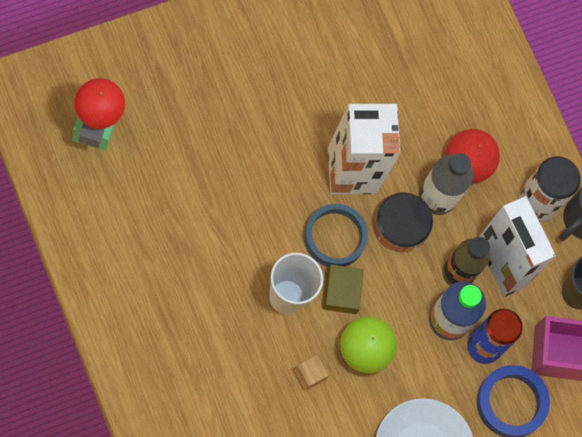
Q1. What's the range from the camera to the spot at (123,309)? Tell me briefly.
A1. The depth is 303cm.

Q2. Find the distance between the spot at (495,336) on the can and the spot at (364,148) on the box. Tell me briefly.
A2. Straight line: 32cm.

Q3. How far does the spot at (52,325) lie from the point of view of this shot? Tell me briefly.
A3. It's roughly 374cm from the lens.

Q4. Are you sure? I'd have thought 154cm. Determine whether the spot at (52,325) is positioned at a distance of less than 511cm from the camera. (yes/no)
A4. yes

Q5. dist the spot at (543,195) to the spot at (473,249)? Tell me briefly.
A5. I get 15cm.

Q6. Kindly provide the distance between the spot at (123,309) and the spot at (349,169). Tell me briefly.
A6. Approximately 39cm.

